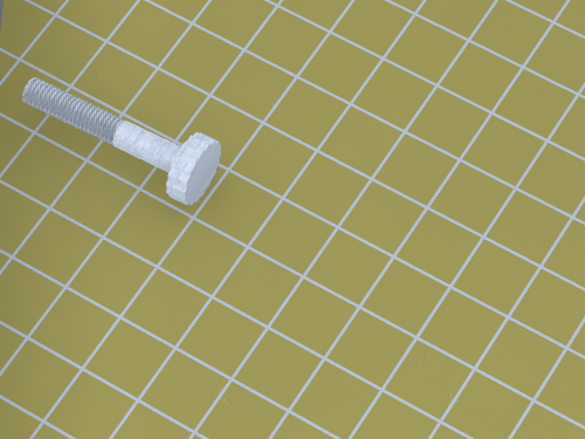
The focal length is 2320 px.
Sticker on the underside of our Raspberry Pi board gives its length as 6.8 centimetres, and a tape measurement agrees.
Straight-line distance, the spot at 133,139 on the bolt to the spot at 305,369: 7.9 centimetres.
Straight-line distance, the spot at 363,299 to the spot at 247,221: 3.9 centimetres.
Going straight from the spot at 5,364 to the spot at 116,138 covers 6.8 centimetres.
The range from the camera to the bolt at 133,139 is 62.7 centimetres.
